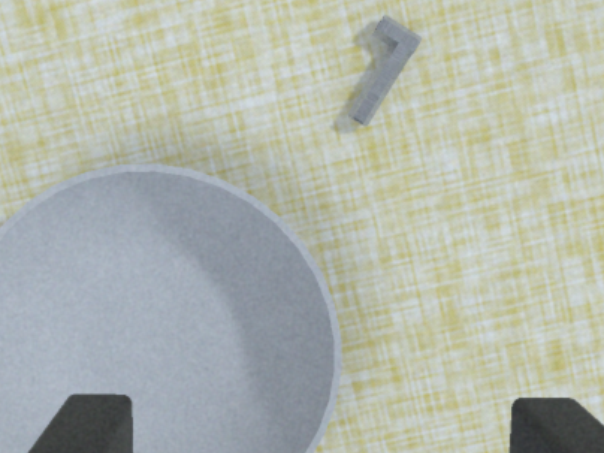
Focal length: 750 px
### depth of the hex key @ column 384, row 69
31.5 cm

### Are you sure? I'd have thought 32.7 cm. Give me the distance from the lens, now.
31.5 cm

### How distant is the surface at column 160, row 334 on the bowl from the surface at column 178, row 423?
4.3 cm

